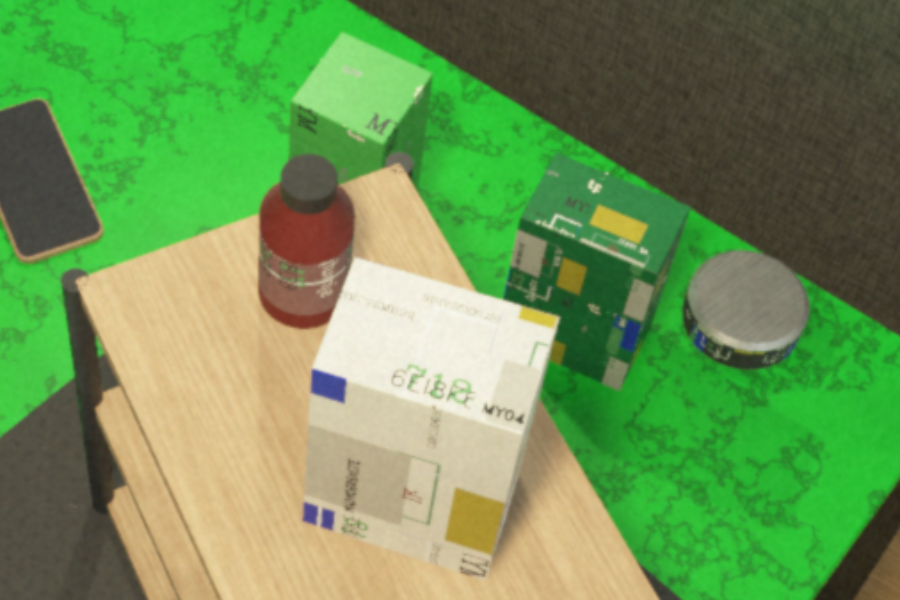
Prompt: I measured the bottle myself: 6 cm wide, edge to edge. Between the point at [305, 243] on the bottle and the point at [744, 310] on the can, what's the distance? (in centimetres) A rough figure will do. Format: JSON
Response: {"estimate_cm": 59}

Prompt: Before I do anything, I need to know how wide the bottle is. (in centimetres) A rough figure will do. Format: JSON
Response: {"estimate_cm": 6}

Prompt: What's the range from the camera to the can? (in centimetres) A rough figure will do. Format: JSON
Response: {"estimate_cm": 168}

